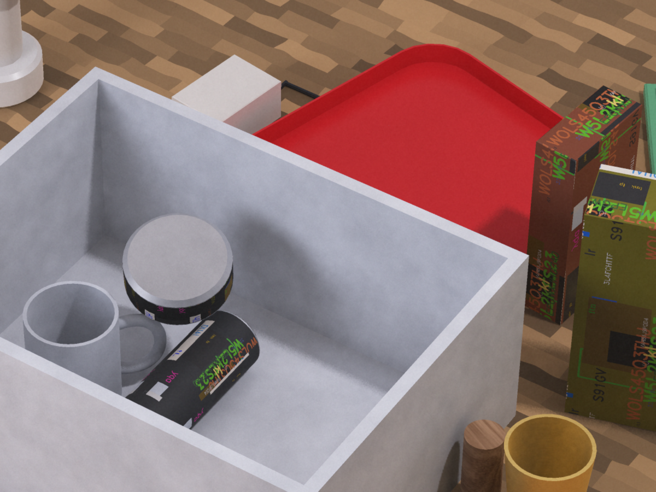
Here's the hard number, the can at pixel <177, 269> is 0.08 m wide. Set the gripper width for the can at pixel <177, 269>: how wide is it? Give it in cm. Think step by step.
Real size ~ 8.0 cm (your figure)
Answer: 8.0 cm
